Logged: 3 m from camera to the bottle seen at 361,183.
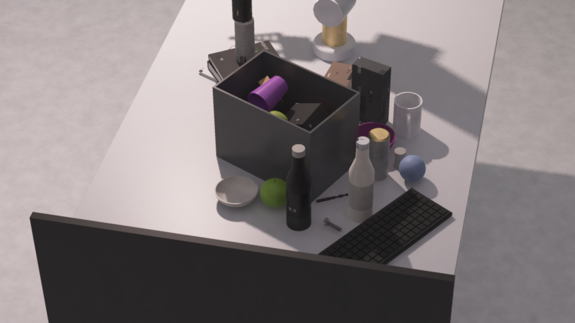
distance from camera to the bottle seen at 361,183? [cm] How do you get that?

Distance from the camera = 300.0 cm (as stated)
Answer: 300.0 cm
